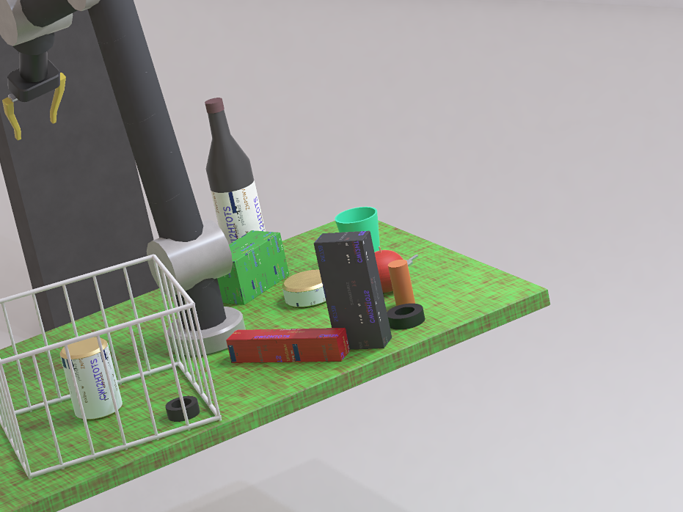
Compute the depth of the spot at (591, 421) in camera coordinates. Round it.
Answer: 5.1 m
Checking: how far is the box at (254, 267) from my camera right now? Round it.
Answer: 4.3 m
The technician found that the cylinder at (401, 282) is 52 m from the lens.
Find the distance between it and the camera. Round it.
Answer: 52 m can't be right. It looks like about 4.1 m.
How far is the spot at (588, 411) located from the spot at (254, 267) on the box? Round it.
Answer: 1.1 m
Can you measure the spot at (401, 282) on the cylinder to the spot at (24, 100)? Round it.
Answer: 0.8 m
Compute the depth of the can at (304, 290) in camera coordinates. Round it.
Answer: 4.2 m
